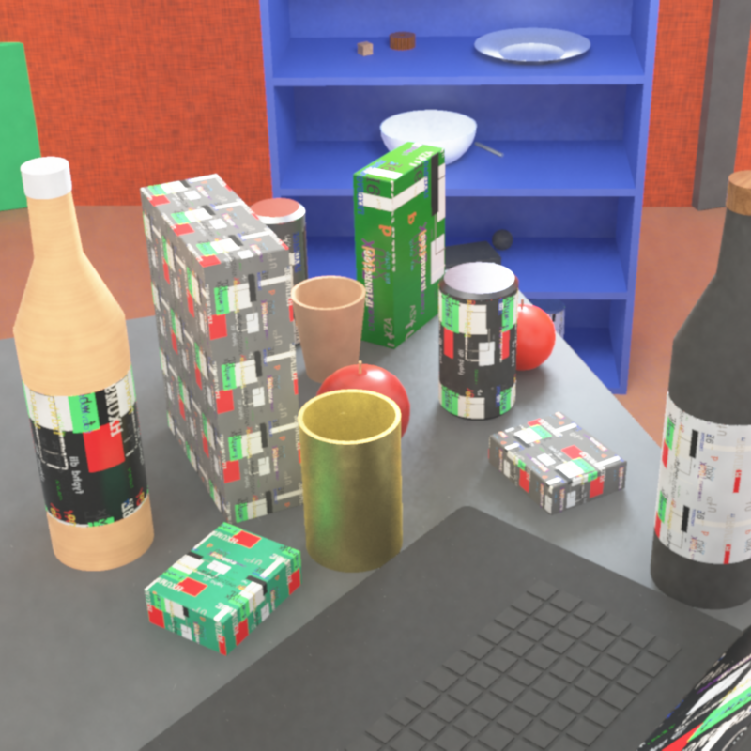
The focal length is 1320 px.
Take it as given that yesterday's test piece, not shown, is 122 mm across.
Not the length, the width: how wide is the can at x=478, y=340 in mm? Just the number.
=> 64
